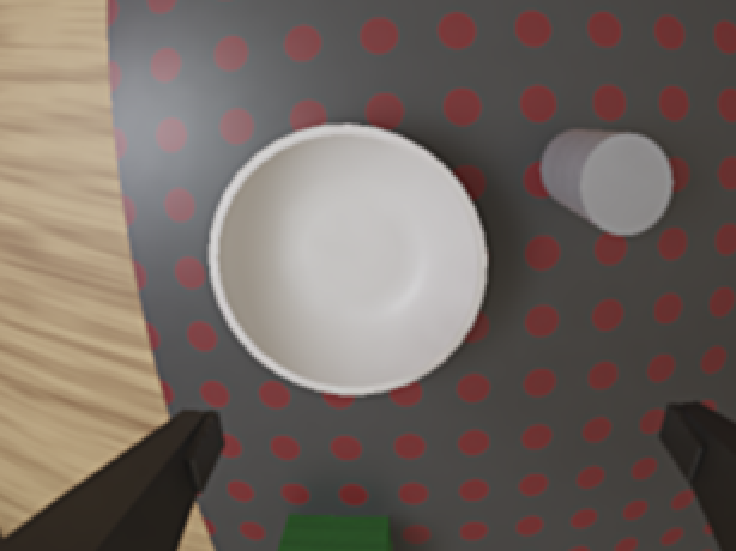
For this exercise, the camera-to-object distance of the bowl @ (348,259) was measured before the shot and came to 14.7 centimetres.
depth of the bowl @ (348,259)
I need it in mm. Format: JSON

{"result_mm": 147}

